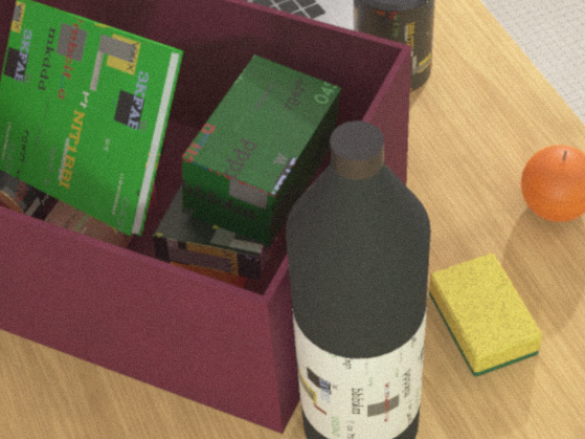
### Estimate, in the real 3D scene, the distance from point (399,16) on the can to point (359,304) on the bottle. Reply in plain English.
I get 403 millimetres.

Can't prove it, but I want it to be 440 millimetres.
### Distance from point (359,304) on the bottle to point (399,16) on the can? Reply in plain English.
About 403 millimetres.

